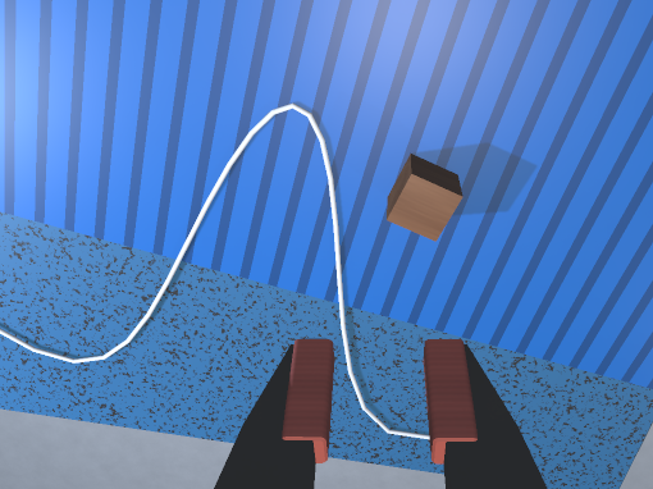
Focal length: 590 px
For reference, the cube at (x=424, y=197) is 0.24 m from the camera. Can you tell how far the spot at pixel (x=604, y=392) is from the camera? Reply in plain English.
0.31 m.
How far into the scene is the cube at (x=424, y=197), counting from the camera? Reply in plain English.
Depth: 0.24 m.
